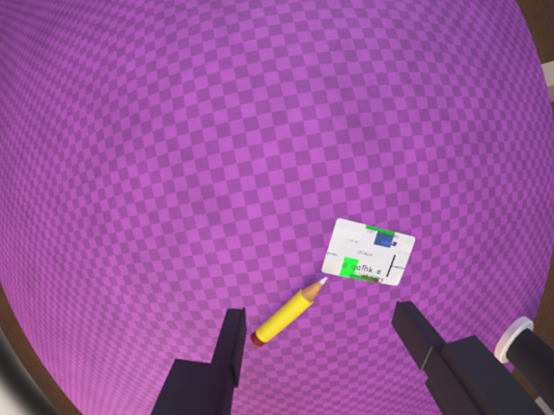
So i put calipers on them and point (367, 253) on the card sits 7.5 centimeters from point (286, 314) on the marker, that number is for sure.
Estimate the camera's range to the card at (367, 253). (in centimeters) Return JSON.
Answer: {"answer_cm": 16.9}
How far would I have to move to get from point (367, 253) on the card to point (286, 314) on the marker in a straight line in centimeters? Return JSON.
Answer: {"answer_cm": 7.5}
